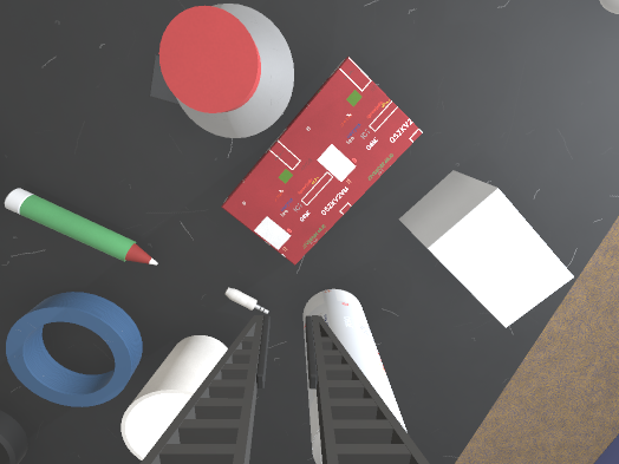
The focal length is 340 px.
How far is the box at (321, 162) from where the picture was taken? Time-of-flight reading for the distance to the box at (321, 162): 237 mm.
237 mm
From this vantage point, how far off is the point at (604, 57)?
252 mm
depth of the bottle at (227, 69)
103 mm
